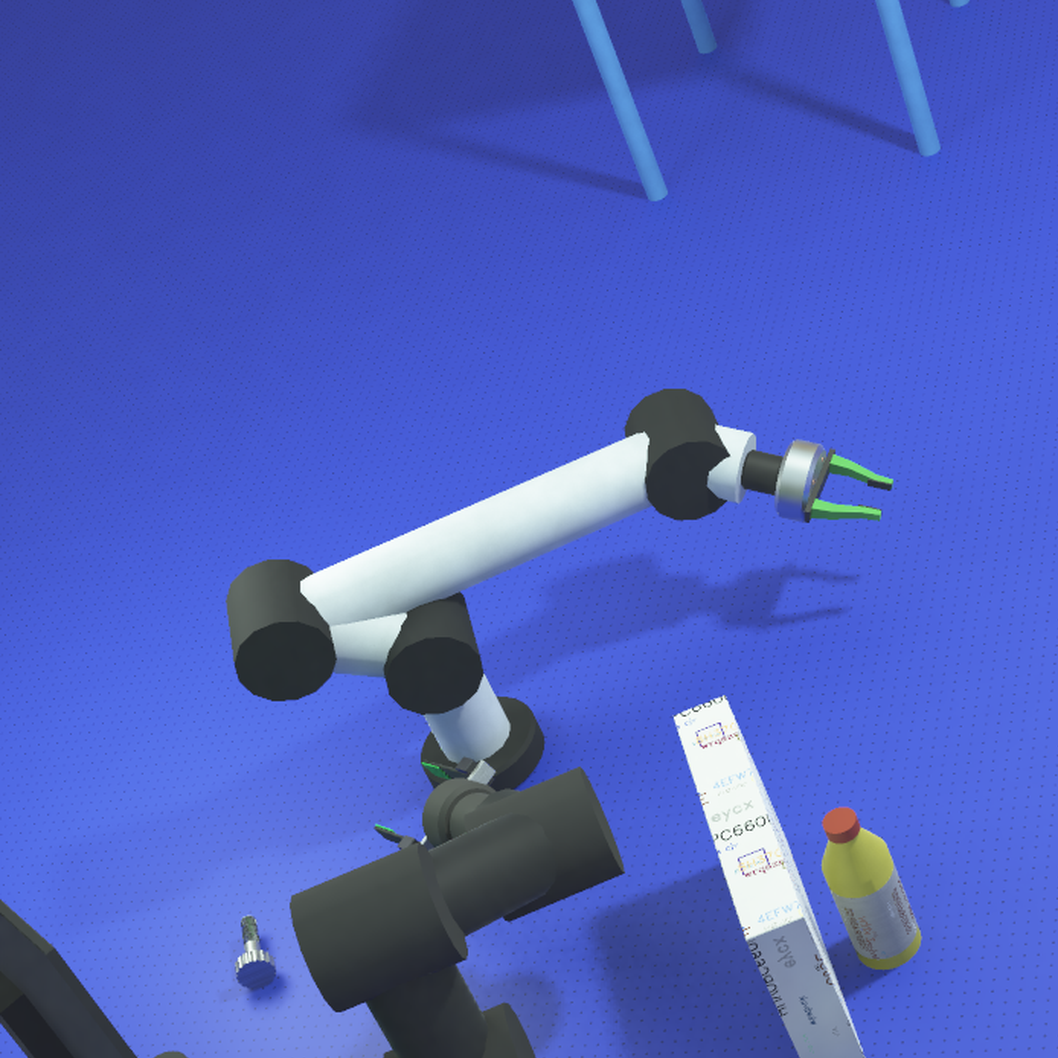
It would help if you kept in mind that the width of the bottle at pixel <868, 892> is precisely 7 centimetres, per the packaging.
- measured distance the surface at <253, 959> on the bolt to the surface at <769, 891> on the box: 73 centimetres
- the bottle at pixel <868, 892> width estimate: 7 centimetres
